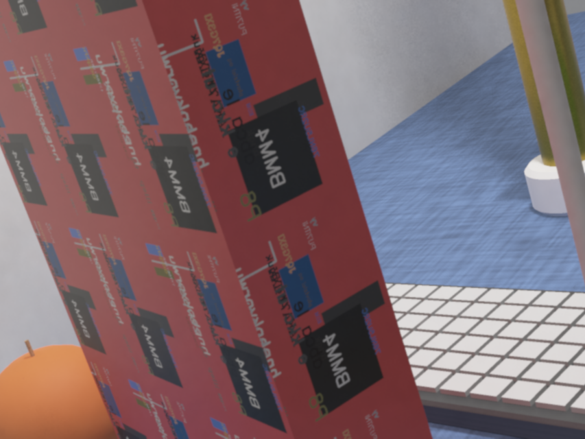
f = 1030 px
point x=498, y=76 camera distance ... 126.8 cm
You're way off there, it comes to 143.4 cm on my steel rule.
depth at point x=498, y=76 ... 143.4 cm
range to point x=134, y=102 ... 39 cm
